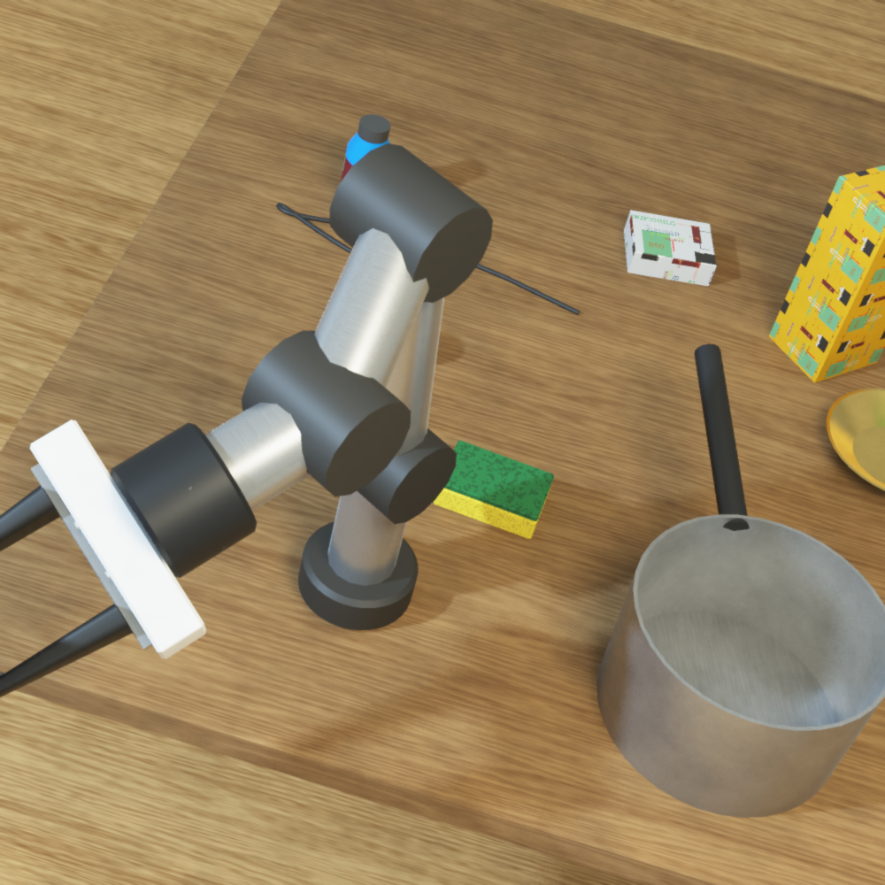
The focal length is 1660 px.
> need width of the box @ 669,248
0.09 meters.
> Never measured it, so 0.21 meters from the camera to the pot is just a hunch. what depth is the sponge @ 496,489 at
1.37 meters.
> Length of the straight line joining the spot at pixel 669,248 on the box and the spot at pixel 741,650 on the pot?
0.49 meters.
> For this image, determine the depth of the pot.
1.33 meters.
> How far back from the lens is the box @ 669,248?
1.66 meters.
